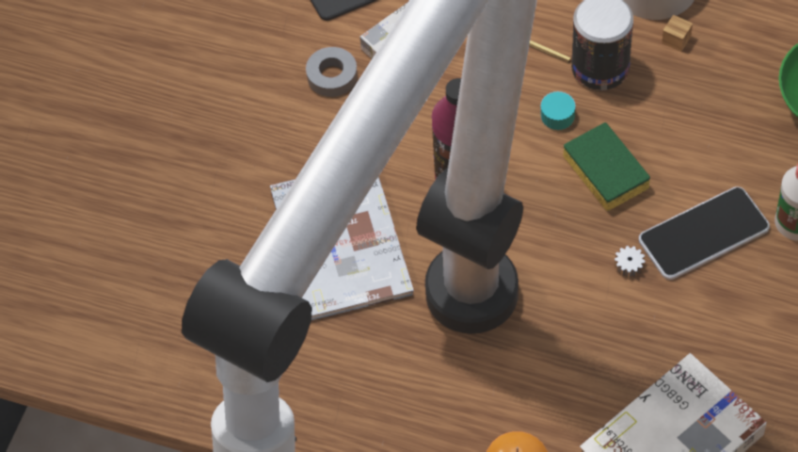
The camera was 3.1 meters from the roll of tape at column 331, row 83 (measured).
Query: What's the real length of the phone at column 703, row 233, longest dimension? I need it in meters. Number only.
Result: 0.17
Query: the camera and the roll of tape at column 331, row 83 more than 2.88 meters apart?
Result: Yes
